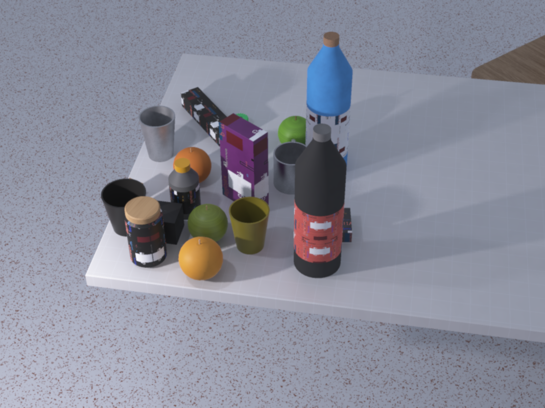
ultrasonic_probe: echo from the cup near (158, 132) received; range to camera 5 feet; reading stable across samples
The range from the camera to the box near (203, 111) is 5.4 feet.
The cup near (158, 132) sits 5 feet from the camera.
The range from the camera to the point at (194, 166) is 4.9 feet.
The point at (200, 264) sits 4.4 feet from the camera.
